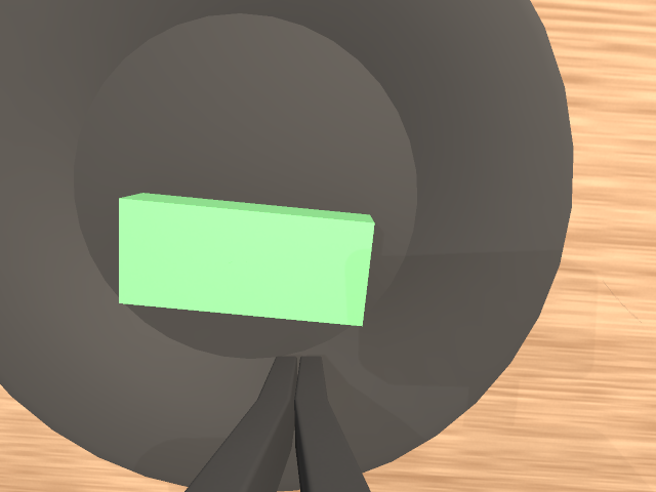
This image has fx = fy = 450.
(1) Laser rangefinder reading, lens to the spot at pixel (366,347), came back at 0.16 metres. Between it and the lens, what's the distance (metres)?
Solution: From what you told me, 0.16 metres.
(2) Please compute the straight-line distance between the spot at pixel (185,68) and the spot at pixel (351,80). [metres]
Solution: Straight line: 0.053 metres.
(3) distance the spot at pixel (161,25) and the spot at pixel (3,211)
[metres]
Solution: Straight line: 0.079 metres.
